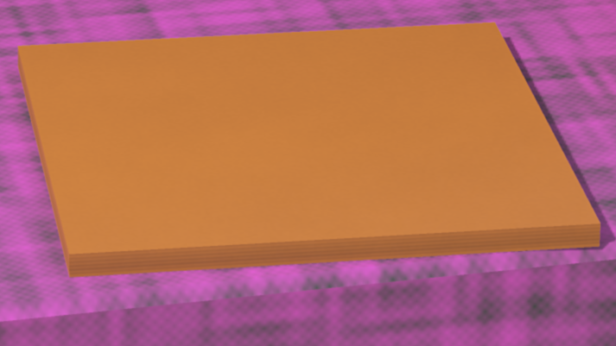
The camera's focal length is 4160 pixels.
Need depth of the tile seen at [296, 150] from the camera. around 67.2cm
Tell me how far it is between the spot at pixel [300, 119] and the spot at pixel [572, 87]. around 5.2cm
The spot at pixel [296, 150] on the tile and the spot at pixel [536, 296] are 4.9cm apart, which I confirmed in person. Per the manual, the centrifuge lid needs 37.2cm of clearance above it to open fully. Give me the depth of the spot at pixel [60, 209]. around 64.6cm
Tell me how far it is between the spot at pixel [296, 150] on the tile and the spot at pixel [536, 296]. 4.9cm
